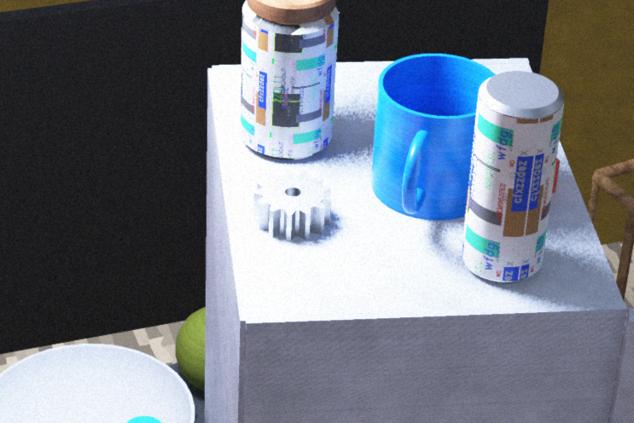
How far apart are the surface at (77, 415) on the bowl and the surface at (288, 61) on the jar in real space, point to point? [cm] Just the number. 50
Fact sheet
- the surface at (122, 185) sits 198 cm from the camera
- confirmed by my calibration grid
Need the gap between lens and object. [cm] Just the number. 198
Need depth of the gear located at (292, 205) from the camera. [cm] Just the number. 118
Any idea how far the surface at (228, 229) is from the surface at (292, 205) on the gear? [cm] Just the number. 5
